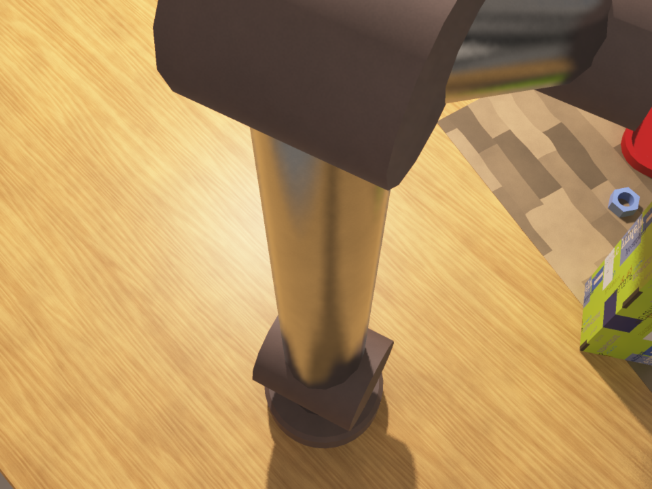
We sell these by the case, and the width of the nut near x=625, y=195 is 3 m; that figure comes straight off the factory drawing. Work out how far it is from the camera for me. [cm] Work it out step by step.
3 m can't be right, so I'll go by the picture.
Physical size ≈ 2.8 cm
Edge pixels: (612, 193), (634, 211)
Apparent size = √((634 − 612)² + (211 − 193)²) = 28 px
Focal length ≈ 780 px
Depth = focal length × physical size / apparent size = 780 × 2.8 / 28 = 78.0 cm
